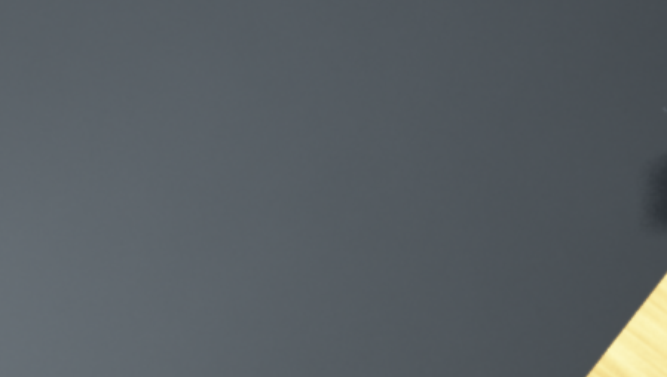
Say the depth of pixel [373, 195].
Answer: 0.27 m
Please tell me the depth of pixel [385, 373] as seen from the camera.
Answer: 0.27 m
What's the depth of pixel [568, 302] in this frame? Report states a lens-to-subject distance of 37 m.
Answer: It looks closer to 0.26 m, so I'd double-check that 37 m.
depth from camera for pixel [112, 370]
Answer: 0.27 m
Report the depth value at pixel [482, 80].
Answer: 0.26 m
